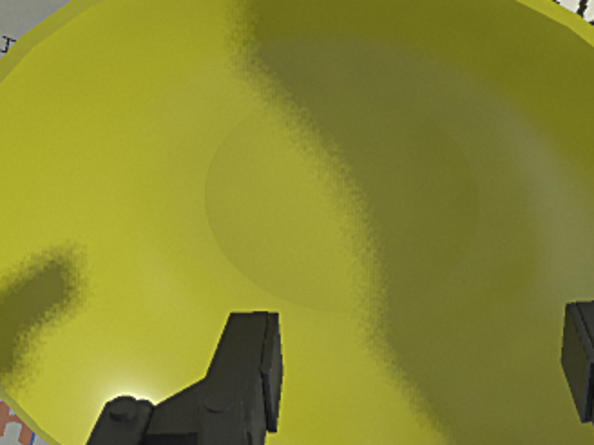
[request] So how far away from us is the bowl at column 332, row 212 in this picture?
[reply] approximately 256 mm
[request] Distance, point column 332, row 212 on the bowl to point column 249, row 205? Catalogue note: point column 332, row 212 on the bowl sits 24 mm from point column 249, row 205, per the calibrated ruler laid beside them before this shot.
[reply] 24 mm
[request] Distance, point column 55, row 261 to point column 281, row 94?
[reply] approximately 78 mm
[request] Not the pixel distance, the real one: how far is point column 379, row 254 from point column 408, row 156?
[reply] approximately 35 mm
